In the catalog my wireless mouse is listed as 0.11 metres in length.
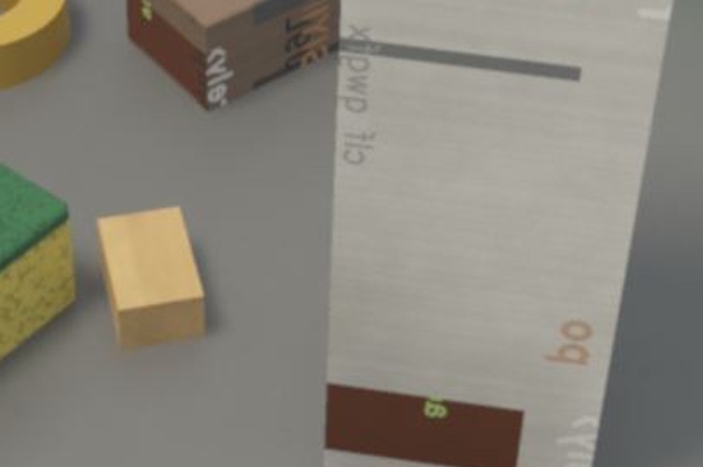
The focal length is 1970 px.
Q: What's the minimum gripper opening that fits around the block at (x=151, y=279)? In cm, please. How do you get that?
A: Distance from the camera ≈ 57.2 cm
Opposite edges: (106, 288), (194, 268)
Apparent size = √((194 - 106)² + (288 - 268)²) = 90 px
Real size = distance from the camera × apparent size / focal length = 57.2 × 90 / 1970 = 2.6 cm
